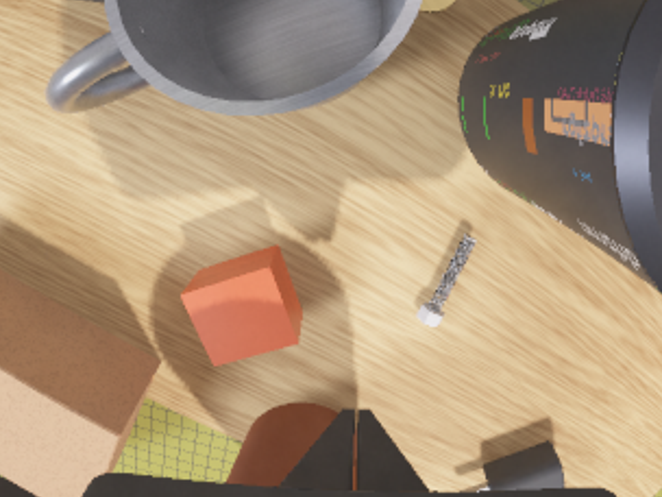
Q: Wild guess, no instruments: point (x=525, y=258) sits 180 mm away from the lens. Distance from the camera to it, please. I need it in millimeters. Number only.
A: 181
